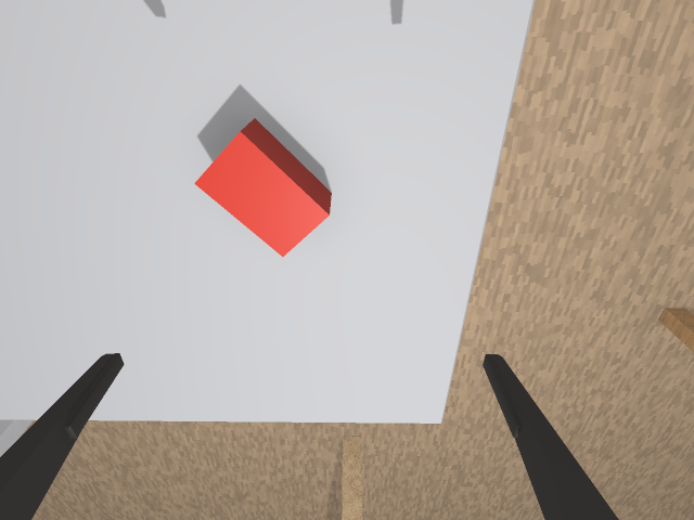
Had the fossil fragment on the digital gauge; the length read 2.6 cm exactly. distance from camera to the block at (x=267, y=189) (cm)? 23 cm
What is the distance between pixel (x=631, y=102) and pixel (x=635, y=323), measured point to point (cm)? 81 cm
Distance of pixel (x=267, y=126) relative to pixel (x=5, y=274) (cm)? 25 cm
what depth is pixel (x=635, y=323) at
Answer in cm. 139 cm
